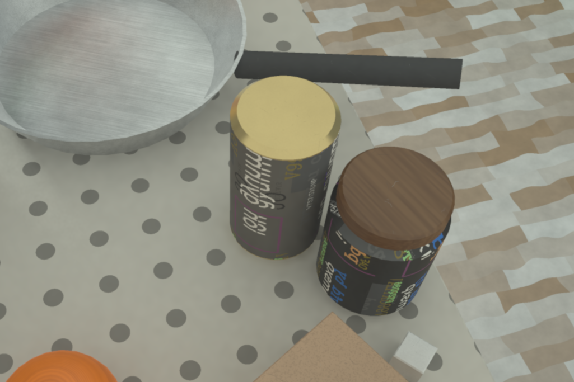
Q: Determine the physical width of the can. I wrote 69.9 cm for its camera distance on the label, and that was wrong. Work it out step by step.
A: Depth ≈ 41.1 cm
Edge pixels: (230, 166), (331, 169)
Size in pixels = √((331 − 230)² + (169 − 166)²) = 101 px
Focal length ≈ 670 px
True size = depth × size in pixels ÷ focal length = 41.1 × 101 ÷ 670 = 6.2 cm
